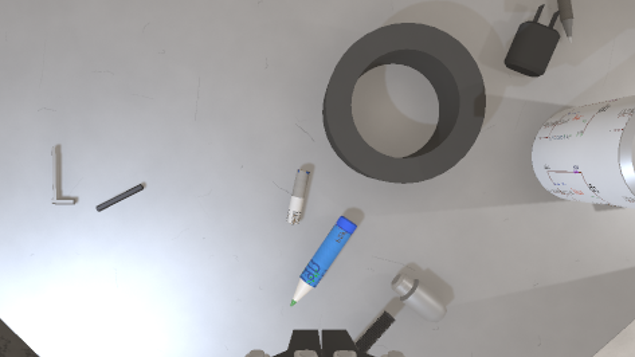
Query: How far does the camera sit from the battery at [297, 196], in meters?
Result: approx. 0.372 m
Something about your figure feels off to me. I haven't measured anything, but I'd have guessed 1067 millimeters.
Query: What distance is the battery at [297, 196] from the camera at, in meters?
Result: approx. 0.372 m
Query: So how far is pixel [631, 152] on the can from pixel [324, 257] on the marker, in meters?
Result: approx. 0.21 m
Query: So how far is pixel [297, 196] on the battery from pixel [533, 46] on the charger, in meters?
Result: approx. 0.212 m
